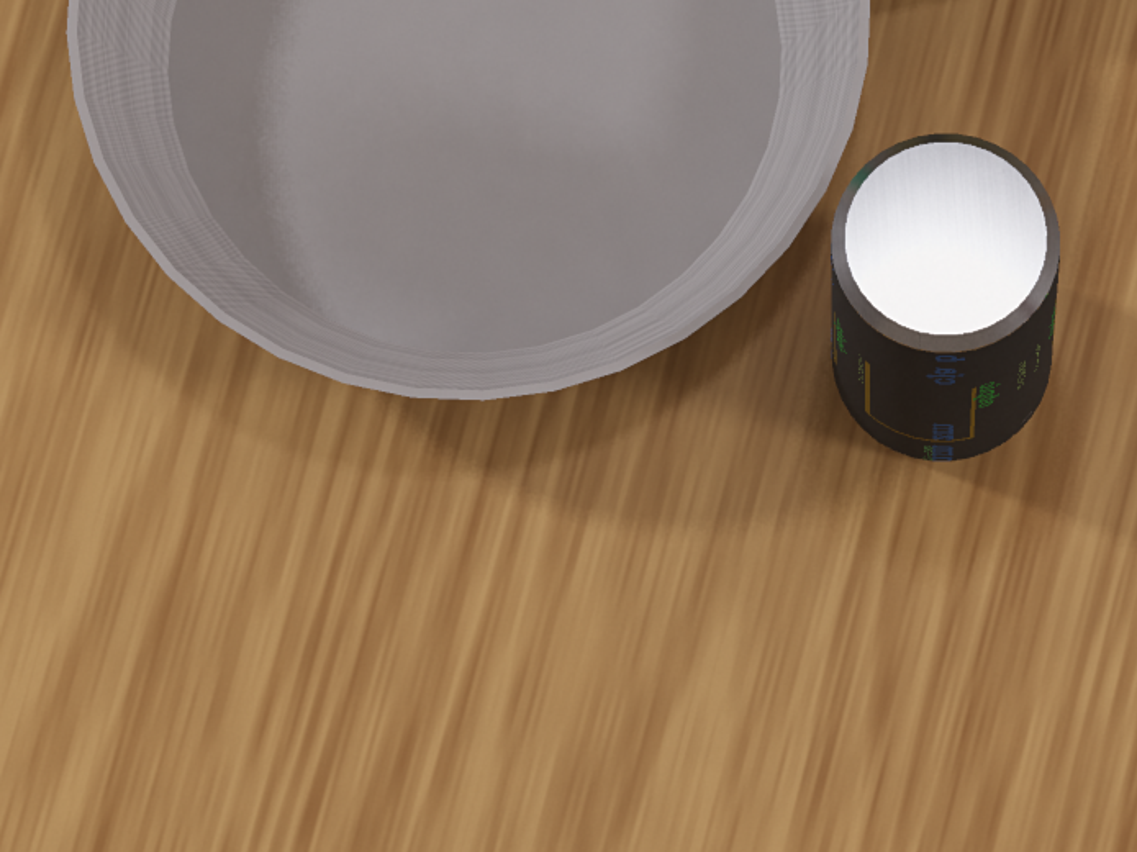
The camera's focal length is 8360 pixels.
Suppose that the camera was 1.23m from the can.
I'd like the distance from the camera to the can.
The answer is 1.23m.
